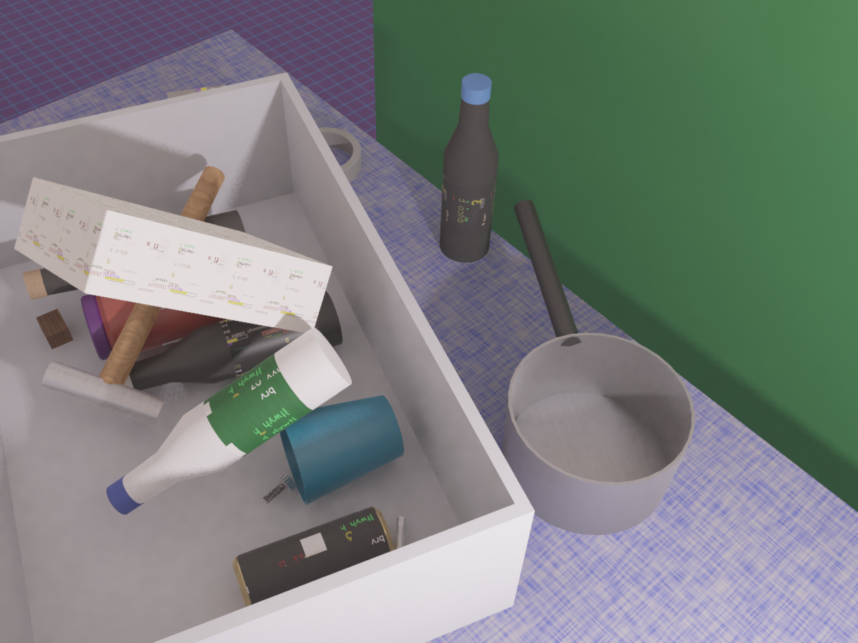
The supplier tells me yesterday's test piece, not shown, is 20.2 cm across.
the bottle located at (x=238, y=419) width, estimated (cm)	5.8
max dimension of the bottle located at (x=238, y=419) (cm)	23.6
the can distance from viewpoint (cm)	77.6
